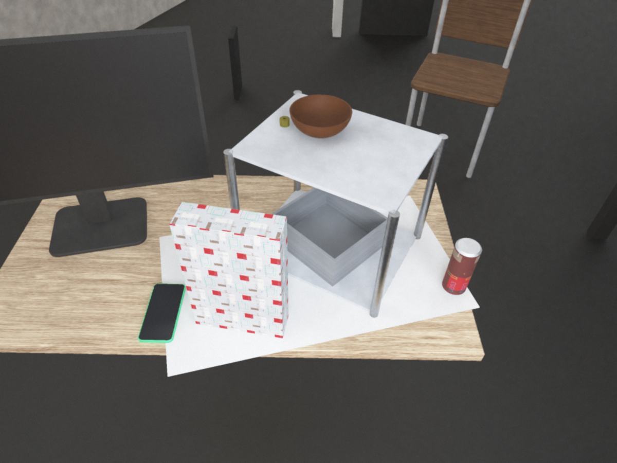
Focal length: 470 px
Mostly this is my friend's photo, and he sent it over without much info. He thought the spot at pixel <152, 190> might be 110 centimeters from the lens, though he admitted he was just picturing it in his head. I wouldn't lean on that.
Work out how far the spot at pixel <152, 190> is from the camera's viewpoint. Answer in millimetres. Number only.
1267
